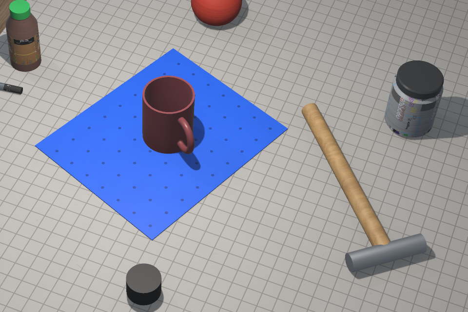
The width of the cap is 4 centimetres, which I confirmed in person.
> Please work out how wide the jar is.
6 centimetres
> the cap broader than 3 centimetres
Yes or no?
Yes
